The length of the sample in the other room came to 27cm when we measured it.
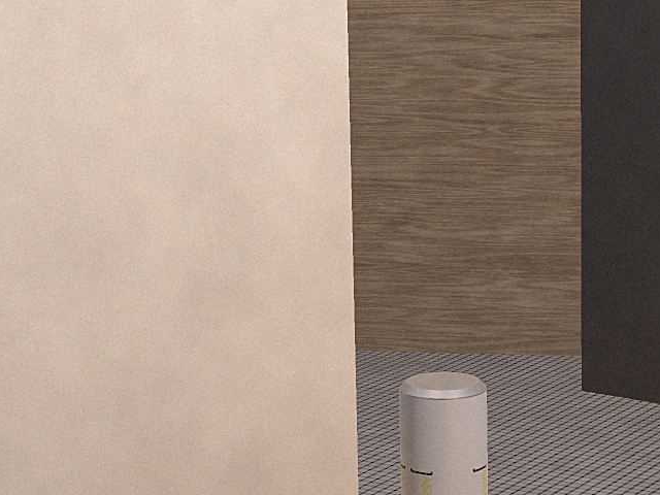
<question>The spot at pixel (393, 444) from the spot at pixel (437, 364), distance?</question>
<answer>63.3cm</answer>
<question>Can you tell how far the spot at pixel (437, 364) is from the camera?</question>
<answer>441cm</answer>
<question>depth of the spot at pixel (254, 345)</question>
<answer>100.3cm</answer>
